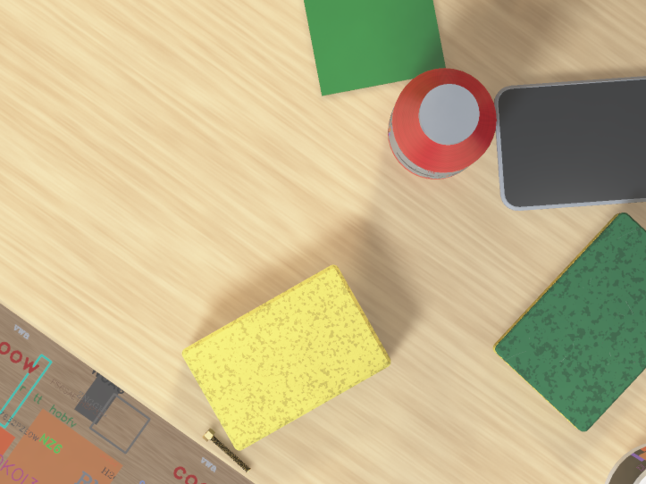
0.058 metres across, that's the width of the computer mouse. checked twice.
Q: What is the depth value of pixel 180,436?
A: Estimated at 1.988 metres.
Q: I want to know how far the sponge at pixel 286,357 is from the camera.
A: About 1.225 metres from the camera.
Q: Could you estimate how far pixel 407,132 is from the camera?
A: It's 1.149 metres away.
